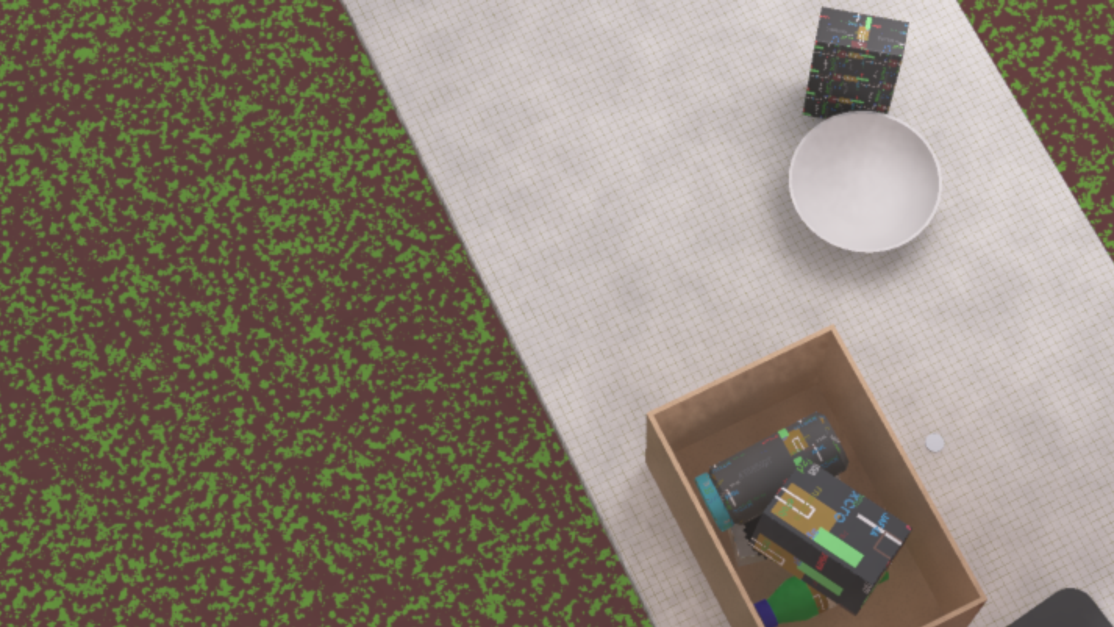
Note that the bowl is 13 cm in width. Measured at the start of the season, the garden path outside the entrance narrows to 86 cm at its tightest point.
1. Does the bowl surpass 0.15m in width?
no
